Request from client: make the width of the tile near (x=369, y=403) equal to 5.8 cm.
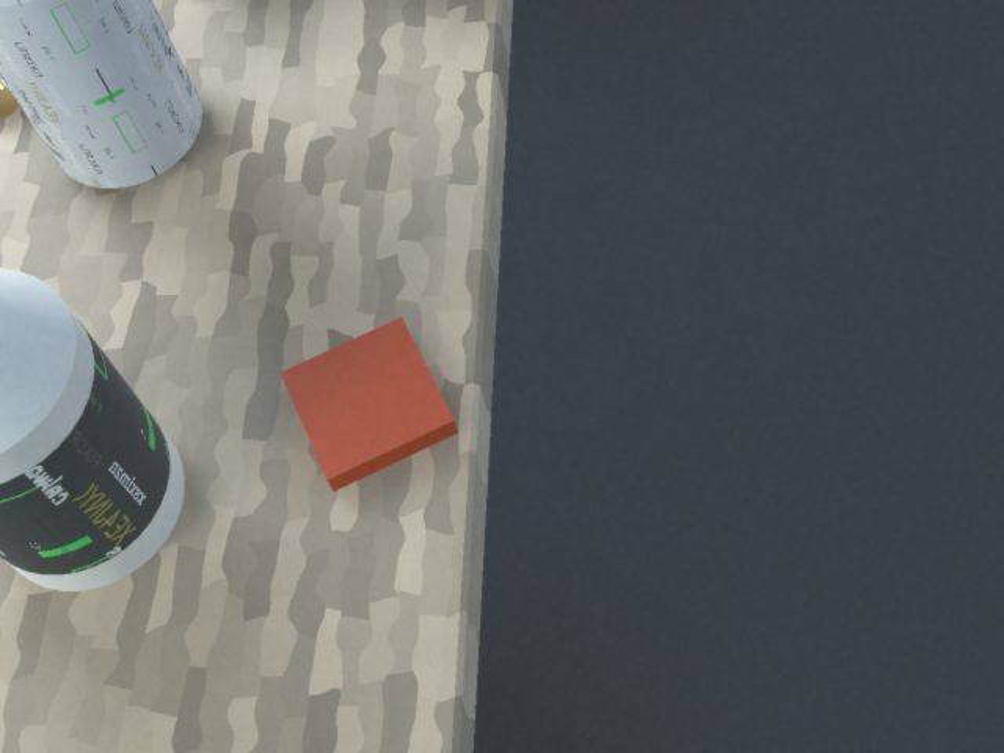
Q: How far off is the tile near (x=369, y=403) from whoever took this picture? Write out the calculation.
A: Actual size ≈ 4.6 cm
Endpoints: (306, 432), (430, 374)
Size in pixels = sqrt((430 - 306)^2 + (432 - 374)^2) = 137 px
Focal length ≈ 1400 px
Depth = focal length * actual size / size in pixels = 1400 * 4.6 / 137 = 47.0 cm
